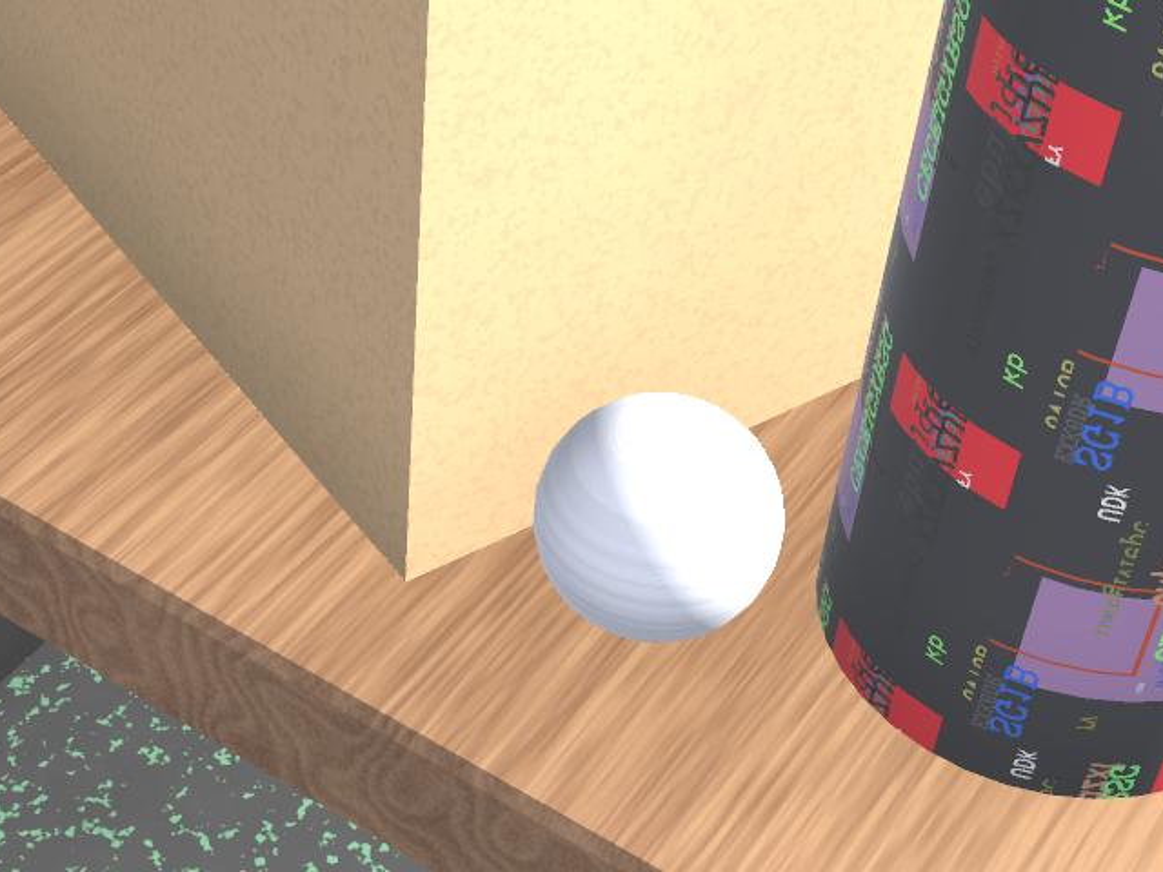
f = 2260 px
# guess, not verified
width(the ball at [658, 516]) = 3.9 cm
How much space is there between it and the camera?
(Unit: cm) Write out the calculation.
Real size: about 3.6 cm
Edge pixels: (535, 517), (782, 517)
Size in pixels = 782 - 535 = 247 px
Distance = focal length * real size / size in pixels = 2260 * 3.6 / 247 = 32.9 cm
